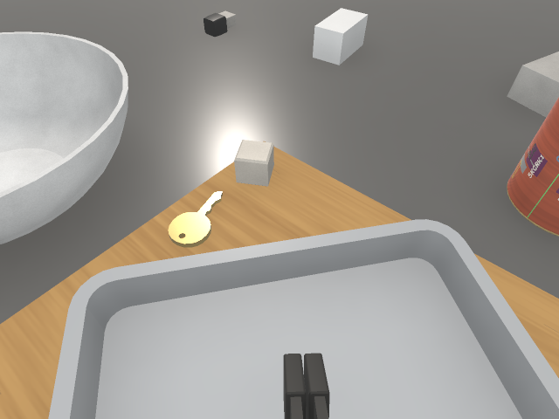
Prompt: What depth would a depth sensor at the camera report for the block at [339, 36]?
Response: 14.1 inches

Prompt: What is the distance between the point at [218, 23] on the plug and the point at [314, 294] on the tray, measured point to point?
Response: 13.1 inches

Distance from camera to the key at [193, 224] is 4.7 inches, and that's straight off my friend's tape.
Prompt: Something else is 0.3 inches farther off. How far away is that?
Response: 5 inches

